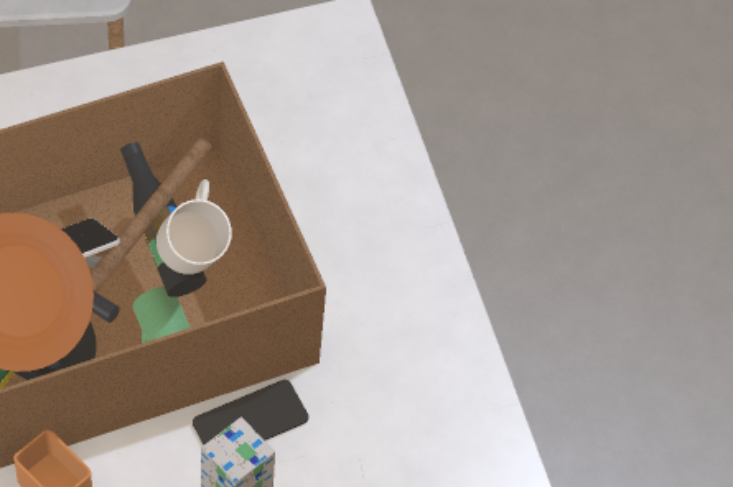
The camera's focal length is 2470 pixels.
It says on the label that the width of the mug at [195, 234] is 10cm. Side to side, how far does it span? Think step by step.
Actual size: about 10.0 cm, as given
Answer: 10.0 cm
